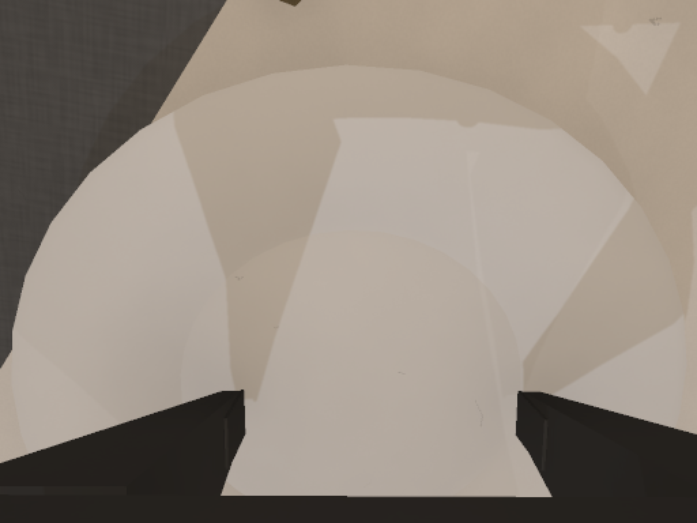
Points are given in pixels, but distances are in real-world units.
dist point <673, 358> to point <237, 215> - 136 millimeters
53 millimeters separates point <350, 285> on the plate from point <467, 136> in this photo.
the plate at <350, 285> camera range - 128 millimeters
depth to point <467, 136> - 105 millimeters
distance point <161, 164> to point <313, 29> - 53 millimeters
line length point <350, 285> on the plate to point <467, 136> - 53 millimeters
